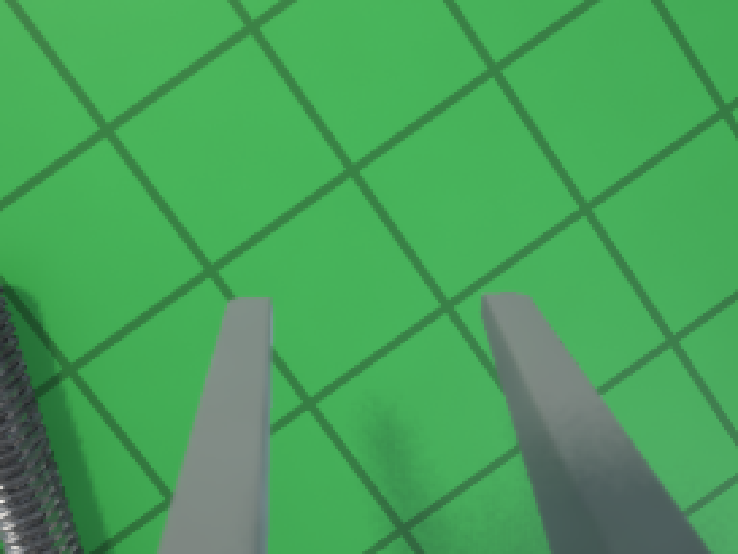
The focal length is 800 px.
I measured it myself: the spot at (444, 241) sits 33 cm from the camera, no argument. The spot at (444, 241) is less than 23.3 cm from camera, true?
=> No
